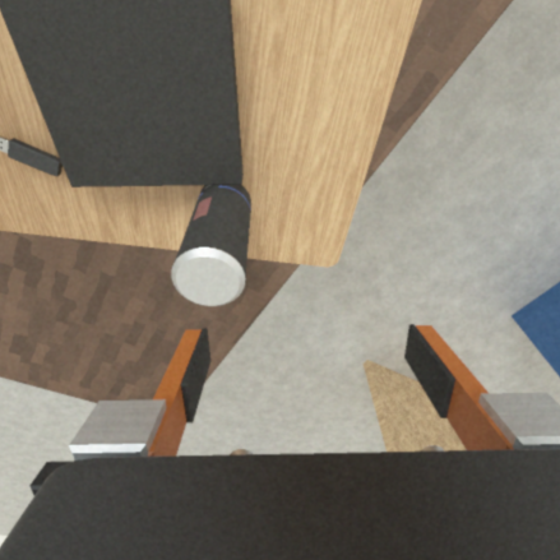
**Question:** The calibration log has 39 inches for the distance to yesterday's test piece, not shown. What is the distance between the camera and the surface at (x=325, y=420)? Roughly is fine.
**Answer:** Roughly 80 inches

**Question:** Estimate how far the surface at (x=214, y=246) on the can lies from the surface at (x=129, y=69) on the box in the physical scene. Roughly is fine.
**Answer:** Roughly 6 inches

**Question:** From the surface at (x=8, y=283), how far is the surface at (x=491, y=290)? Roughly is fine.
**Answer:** Roughly 62 inches

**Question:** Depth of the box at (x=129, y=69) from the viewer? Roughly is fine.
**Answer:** Roughly 10 inches

